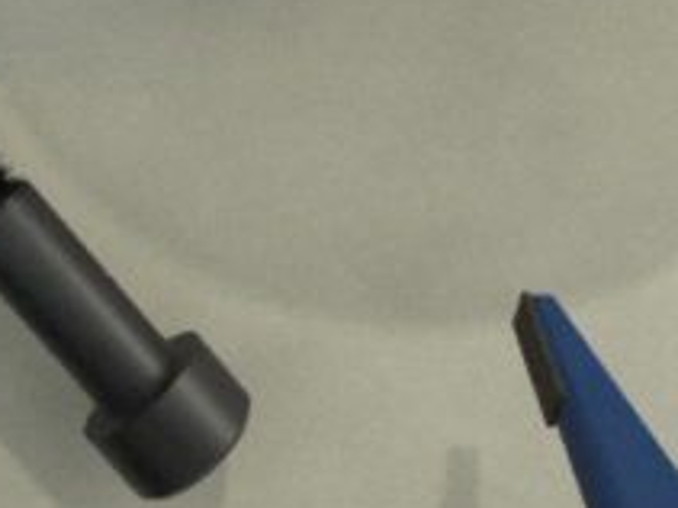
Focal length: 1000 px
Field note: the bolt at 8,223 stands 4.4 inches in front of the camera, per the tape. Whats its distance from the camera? 4.4 inches
